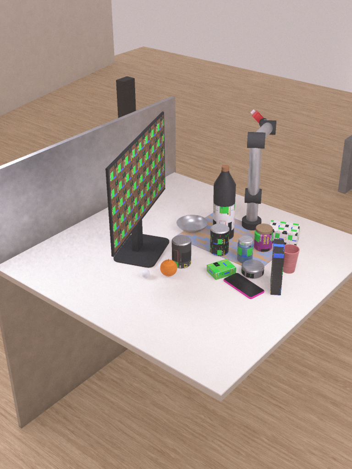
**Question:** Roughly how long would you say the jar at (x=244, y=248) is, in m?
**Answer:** My estimate is 0.1 m.

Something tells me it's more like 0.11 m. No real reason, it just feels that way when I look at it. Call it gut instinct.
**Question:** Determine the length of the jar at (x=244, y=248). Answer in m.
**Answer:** It's about 0.1 m long.

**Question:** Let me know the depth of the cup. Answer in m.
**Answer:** Around 2.43 m.

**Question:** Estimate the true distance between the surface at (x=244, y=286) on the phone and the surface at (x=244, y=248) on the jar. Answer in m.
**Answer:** ~0.17 m

